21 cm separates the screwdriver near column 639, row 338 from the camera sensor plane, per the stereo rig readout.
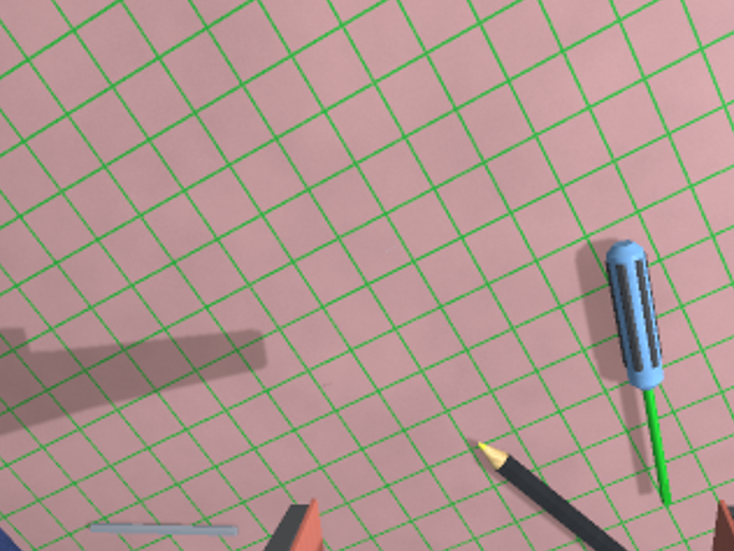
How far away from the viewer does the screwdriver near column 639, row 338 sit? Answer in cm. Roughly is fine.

21 cm.

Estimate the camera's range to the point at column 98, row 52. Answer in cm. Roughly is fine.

24 cm.

